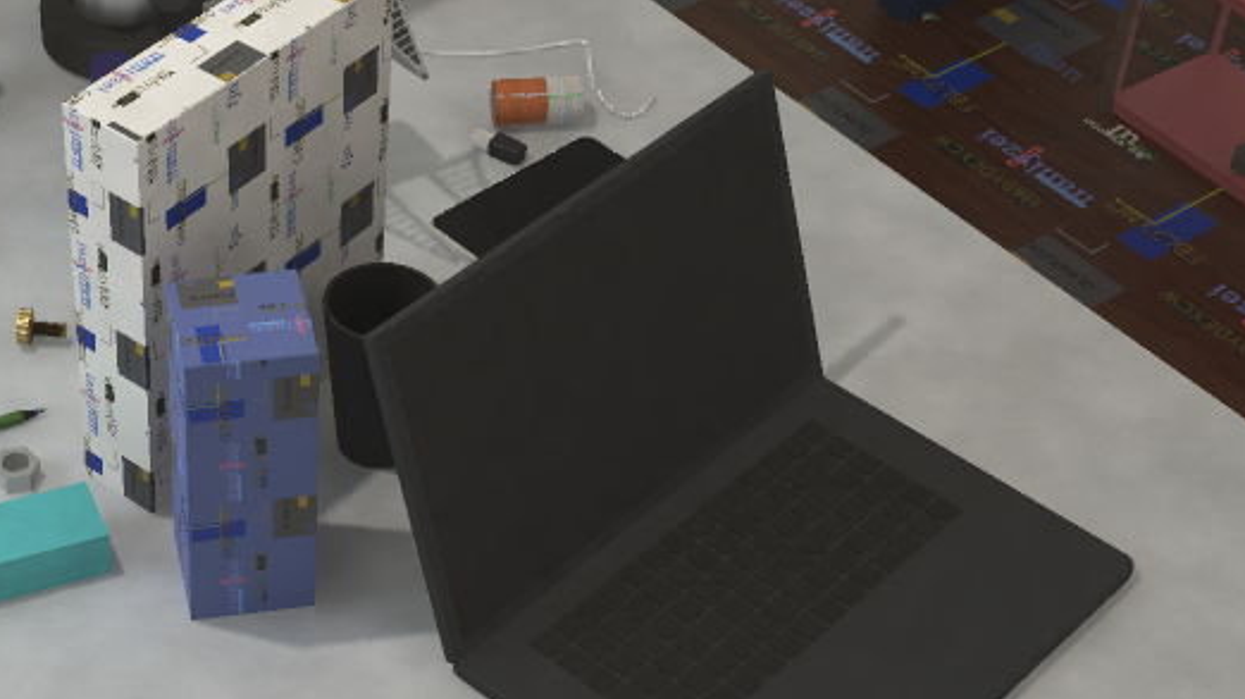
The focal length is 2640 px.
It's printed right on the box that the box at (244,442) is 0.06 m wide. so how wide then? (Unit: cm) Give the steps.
Physical span ≈ 6.0 cm (as stated)
So the width is 6.0 cm.
